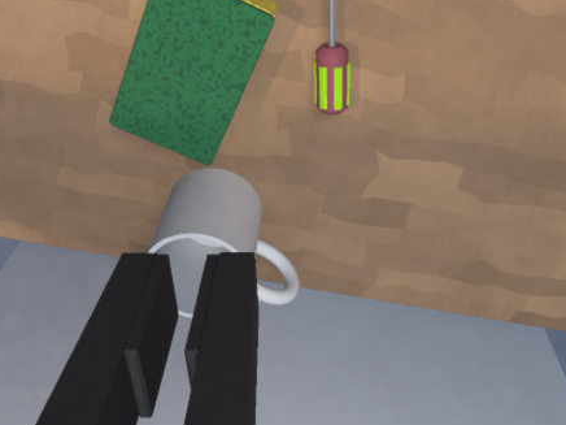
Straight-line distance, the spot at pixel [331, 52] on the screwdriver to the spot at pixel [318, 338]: 58.2 cm.
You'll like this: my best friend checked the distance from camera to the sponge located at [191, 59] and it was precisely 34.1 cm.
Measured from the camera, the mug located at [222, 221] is 36.9 cm away.
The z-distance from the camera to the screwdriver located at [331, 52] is 35.1 cm.
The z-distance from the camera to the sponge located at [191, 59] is 34.1 cm.
